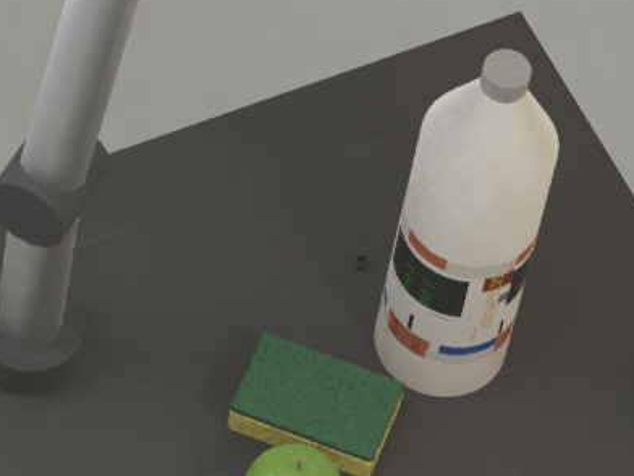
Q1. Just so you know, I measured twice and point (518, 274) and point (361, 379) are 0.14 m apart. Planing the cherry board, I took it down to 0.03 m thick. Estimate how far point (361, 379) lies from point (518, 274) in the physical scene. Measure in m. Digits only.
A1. 0.14

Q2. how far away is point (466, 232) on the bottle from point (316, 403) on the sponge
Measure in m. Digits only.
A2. 0.19

